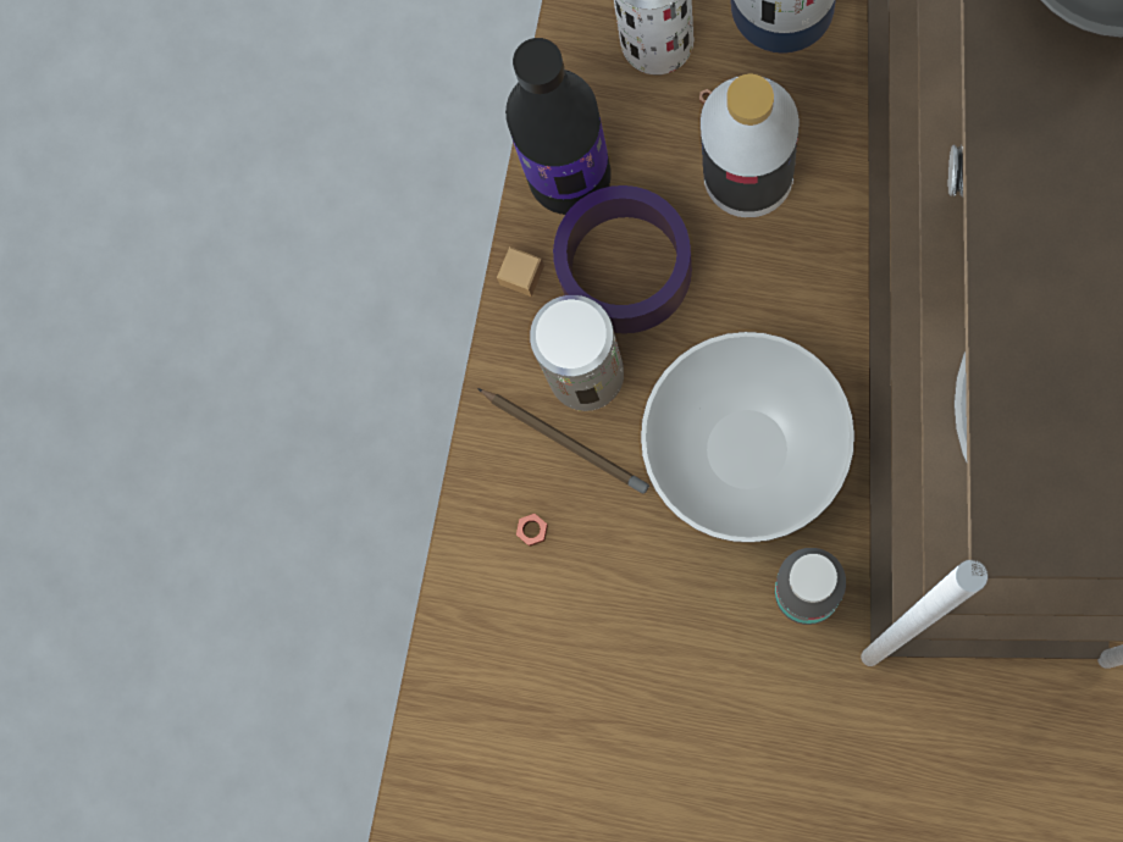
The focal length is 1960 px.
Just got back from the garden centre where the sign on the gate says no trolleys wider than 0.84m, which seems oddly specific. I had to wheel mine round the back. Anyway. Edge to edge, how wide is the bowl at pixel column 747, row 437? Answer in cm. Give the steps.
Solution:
Depth ≈ 132.6 cm
Opposite edges: (673, 510), (821, 362)
Apparent size = √((821 - 673)² + (510 - 362)²) = 209 px
Physical size = depth · apparent size / focal length = 132.6 · 209 / 1960 = 14.1 cm
